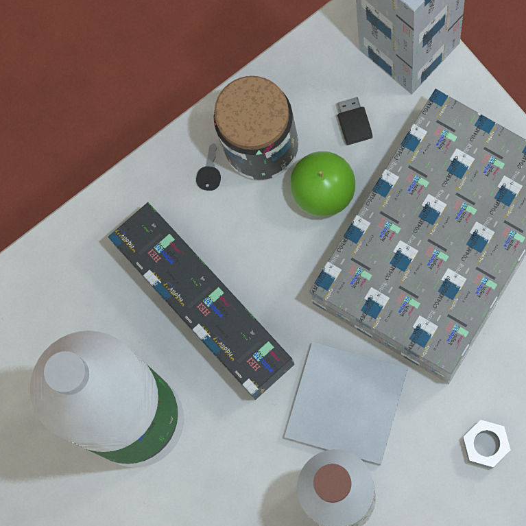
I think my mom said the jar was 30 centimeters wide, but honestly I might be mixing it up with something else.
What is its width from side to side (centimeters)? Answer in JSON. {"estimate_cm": 7}
